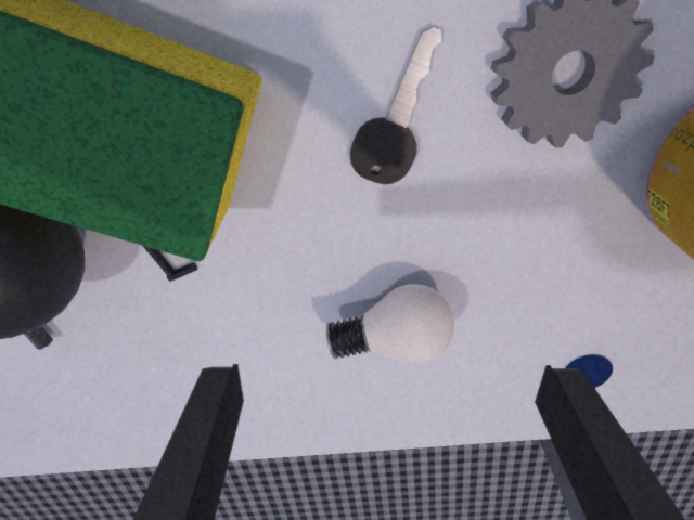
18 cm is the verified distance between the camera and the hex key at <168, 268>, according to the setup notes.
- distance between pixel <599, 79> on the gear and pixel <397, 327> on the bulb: 10.1 cm
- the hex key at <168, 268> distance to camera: 18 cm
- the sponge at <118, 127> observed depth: 11.6 cm
